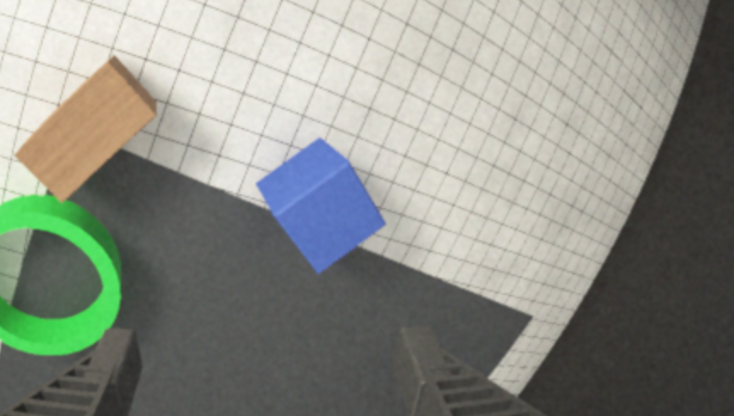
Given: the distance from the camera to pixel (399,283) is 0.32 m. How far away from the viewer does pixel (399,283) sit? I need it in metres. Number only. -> 0.32
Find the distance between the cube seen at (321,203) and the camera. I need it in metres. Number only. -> 0.221
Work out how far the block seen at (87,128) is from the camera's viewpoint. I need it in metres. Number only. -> 0.172
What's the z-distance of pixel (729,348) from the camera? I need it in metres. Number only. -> 0.403
